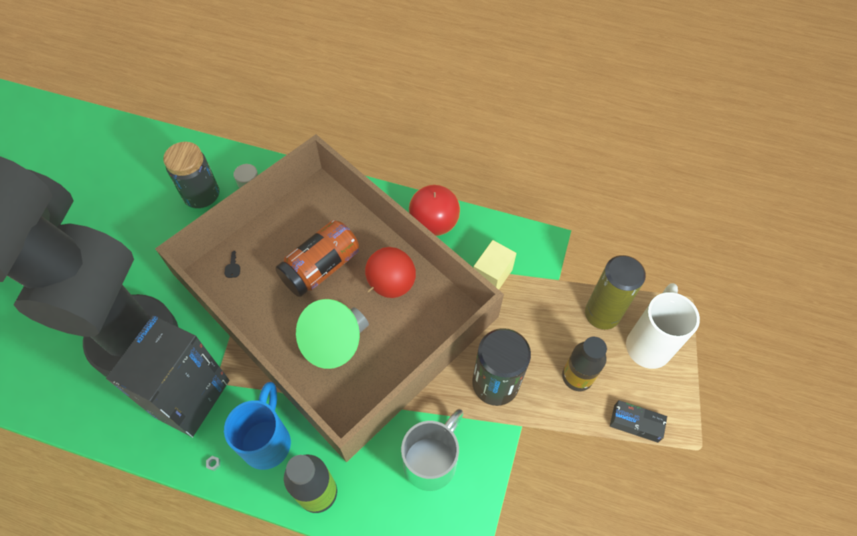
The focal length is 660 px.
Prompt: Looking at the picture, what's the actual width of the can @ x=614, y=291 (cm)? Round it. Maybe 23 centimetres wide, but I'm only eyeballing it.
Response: The physical width of the can @ x=614, y=291 comes out to 5 centimetres.

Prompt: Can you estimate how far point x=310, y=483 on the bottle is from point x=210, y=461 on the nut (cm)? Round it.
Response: The distance from point x=210, y=461 on the nut to point x=310, y=483 on the bottle is 20 centimetres.

